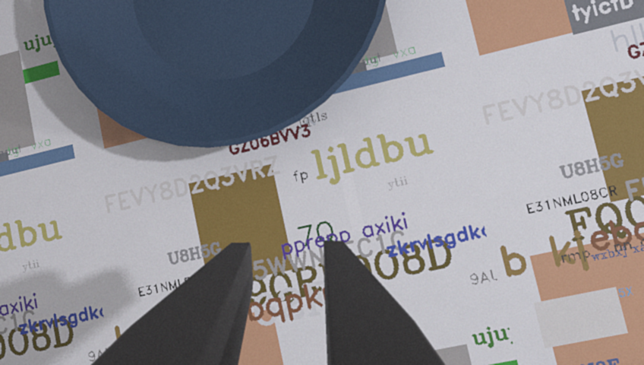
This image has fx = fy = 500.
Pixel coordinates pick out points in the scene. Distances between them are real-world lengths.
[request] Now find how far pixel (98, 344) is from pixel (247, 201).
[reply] 111 mm.
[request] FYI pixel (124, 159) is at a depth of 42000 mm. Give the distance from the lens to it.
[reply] It looks closer to 270 mm, so I'd double-check that 42000 mm.
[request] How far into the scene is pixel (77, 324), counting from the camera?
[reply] 269 mm.
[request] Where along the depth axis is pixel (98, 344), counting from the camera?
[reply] 267 mm.
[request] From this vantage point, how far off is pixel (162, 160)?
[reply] 268 mm.
